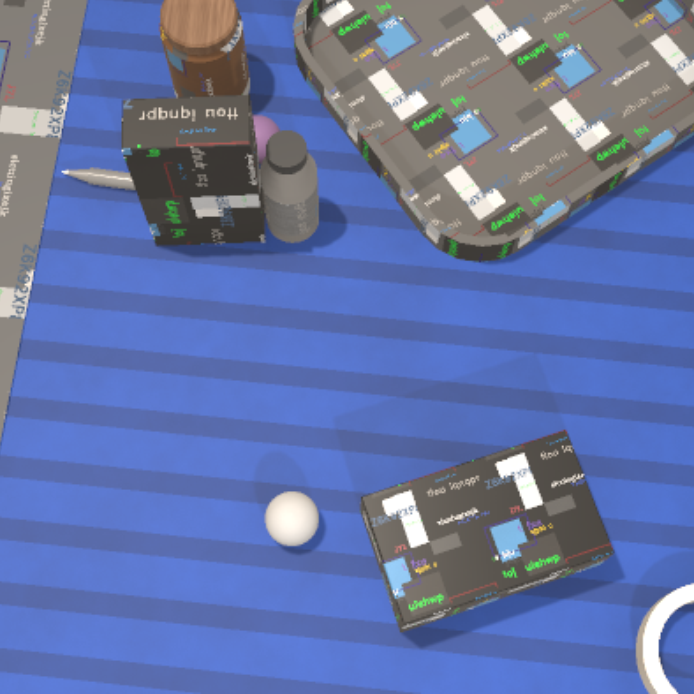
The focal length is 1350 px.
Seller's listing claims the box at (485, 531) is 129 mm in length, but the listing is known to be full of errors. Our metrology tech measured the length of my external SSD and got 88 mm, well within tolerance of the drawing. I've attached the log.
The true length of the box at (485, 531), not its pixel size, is 159 mm.
